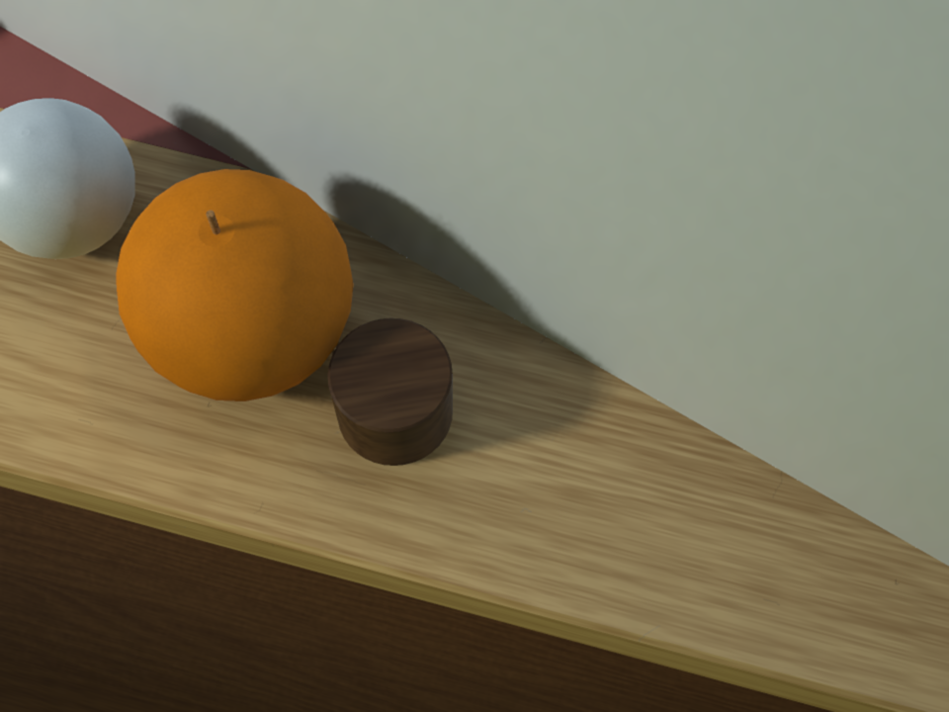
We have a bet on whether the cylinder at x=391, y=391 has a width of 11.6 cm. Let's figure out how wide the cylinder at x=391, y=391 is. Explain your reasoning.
Depth ≈ 37.2 cm
Edges: (330, 392), (452, 392)
Size in pixels = 452 - 330 = 122 px
Focal length ≈ 1150 px
Actual size = depth × size in pixels / focal length = 37.2 × 122 / 1150 = 3.9 cm
